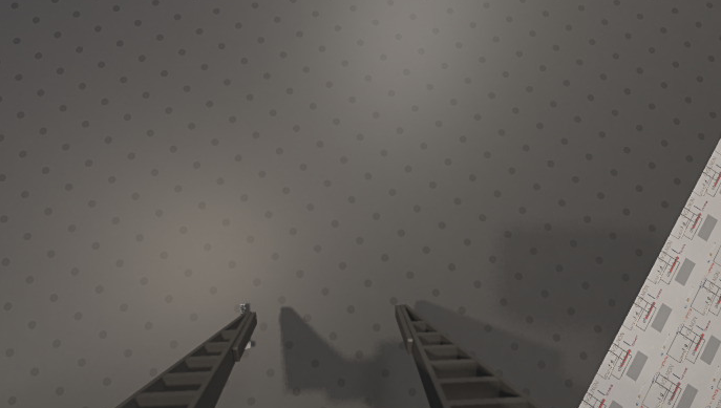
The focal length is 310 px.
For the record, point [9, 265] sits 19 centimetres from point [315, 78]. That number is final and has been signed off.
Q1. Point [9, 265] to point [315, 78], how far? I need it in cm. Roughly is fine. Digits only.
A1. 19

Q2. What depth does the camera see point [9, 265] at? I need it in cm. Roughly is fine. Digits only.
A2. 15

